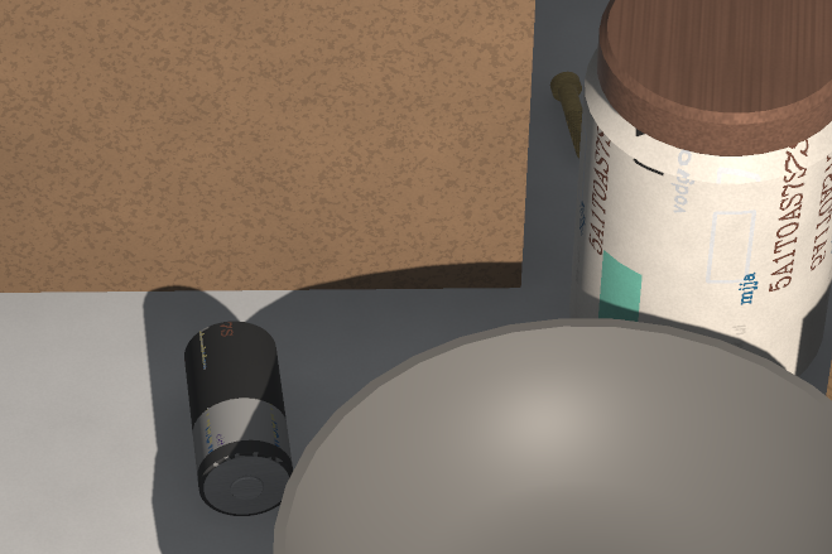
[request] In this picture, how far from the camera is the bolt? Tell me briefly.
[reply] Looks like 0.979 m.
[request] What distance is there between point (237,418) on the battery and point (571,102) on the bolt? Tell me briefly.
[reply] That's roughly 0.177 m.
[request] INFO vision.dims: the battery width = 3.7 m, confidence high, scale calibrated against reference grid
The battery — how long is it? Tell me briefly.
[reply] Estimated 0.056 m.
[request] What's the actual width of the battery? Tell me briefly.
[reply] That 3.7 m doesn't fit this picture. I'd estimate 0.025 m.
